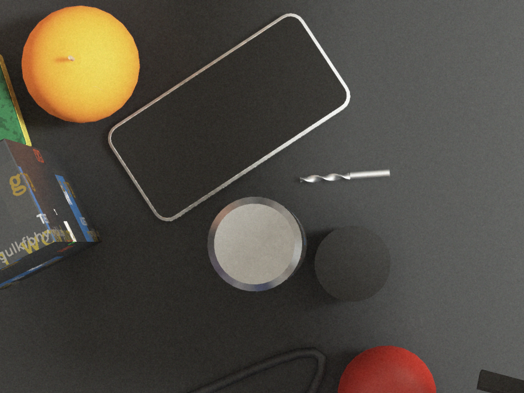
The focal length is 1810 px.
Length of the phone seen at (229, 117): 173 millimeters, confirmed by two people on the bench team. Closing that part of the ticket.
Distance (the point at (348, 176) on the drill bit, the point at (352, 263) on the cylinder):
80 millimeters
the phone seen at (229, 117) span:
173 millimeters
